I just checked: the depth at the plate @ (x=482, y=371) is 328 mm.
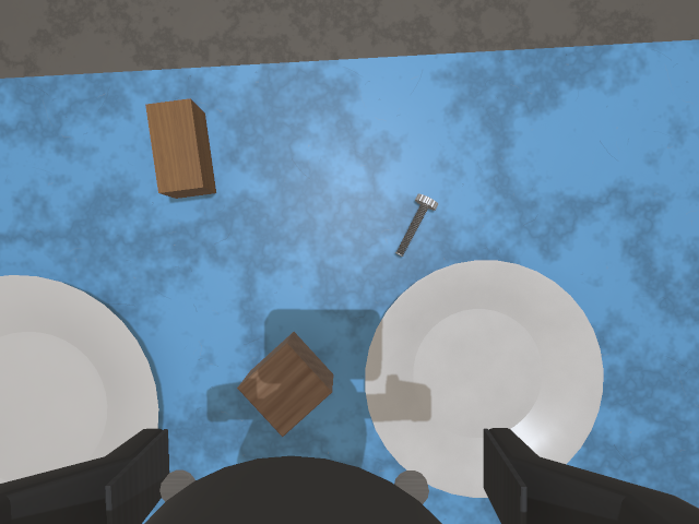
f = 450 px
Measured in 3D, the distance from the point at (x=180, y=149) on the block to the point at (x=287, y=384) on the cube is 168 mm.
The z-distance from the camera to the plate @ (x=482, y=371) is 328 mm.
